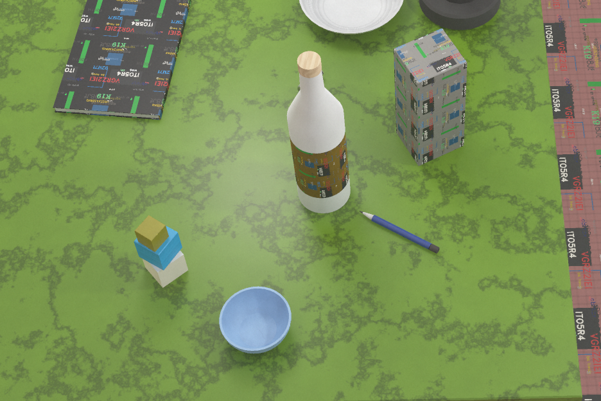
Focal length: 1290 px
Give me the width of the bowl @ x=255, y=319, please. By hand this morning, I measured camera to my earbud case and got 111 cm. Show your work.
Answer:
Depth ≈ 173.5 cm
Opposite edges: (219, 320), (290, 320)
Span in the image = 290 − 219 = 71 px
Actual span = depth × span in the image / focal length = 173.5 × 71 / 1290 = 9.5 cm
